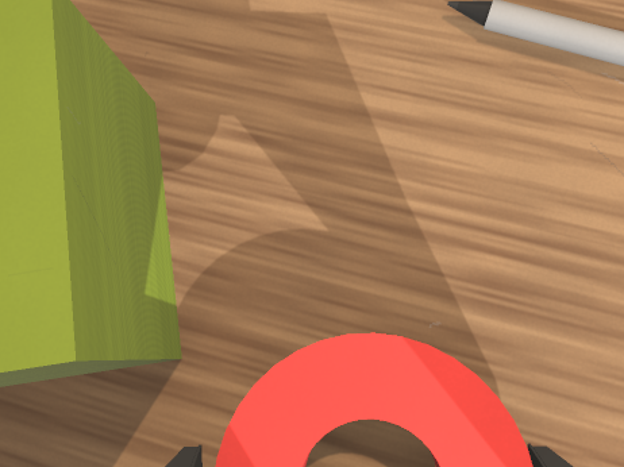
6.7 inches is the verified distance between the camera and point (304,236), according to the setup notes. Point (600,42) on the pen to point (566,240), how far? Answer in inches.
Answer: 2 inches
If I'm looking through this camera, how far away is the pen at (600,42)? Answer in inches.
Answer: The camera is 6.5 inches from the pen at (600,42).
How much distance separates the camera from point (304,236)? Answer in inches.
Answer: No need to estimate: it's 6.7 inches.
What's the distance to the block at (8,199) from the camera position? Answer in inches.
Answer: Depth: 4.4 inches.
